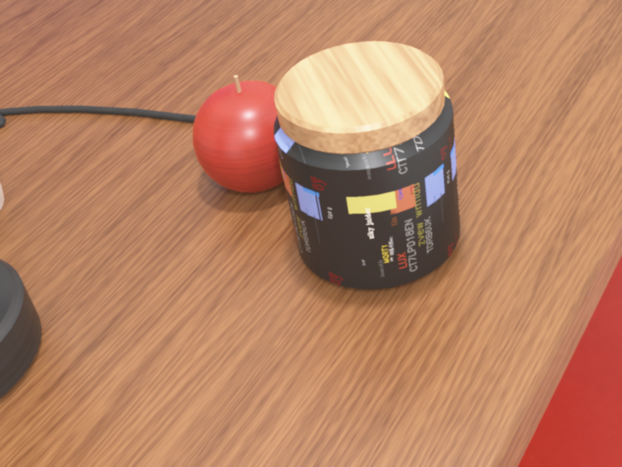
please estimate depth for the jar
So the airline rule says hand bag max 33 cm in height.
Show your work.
Actual size ≈ 8.5 cm
Edge pixels: (285, 183), (454, 147)
Size in the image = √((454 − 285)² + (183 − 147)²) = 173 px
Focal length ≈ 910 px
Depth = focal length × actual size ÷ size in the image = 910 × 8.5 ÷ 173 = 44.7 cm
